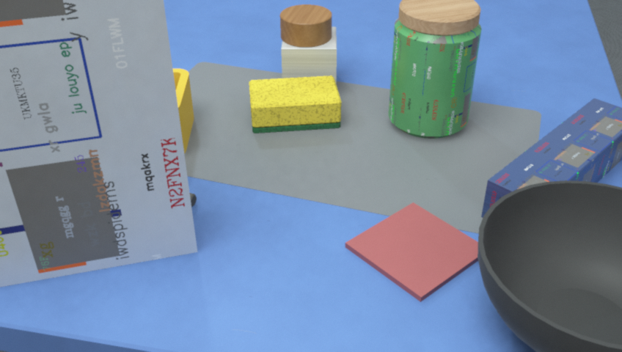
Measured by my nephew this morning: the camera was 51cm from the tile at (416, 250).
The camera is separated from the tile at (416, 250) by 51cm.
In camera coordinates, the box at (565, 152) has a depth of 56cm.
